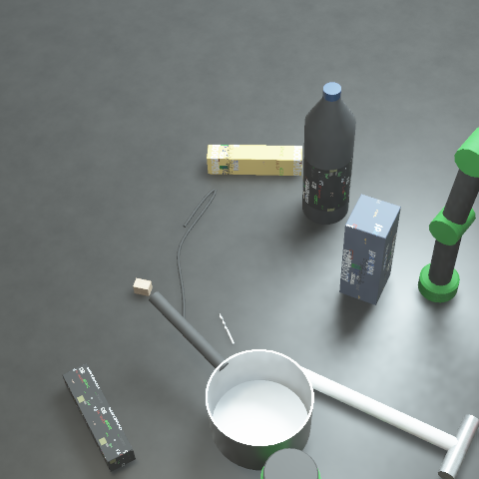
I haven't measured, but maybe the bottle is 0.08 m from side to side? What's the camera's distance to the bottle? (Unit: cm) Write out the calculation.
True size ≈ 8.5 cm
Endpoints: (303, 152), (352, 154)
Size in the image = √((352 - 303)² + (154 - 152)²) = 49 px
Focal length ≈ 960 px
Distance = focal length × true size / size in the image = 960 × 8.5 / 49 = 166.5 cm
